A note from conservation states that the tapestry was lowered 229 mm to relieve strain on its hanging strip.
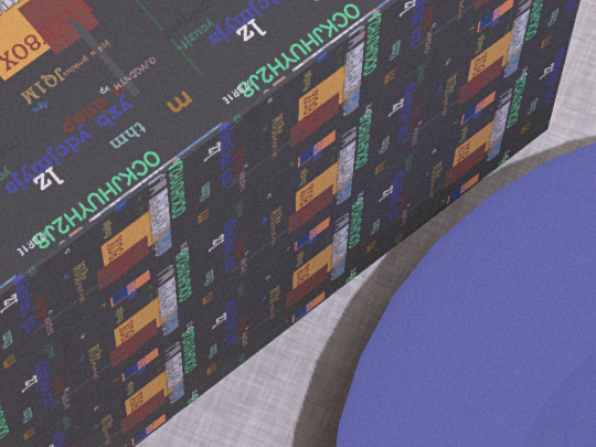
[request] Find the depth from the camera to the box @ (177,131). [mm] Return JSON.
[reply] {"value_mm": 569}
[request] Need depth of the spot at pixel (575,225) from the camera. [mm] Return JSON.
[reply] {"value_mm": 723}
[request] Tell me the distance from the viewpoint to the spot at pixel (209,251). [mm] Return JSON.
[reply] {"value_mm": 628}
